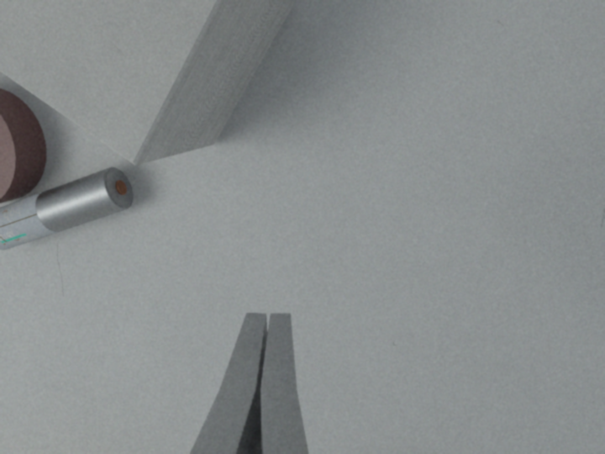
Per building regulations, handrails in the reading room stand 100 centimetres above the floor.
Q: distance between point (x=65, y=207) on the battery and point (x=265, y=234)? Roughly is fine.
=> 8 centimetres.
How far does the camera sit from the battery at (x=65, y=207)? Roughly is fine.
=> 22 centimetres.
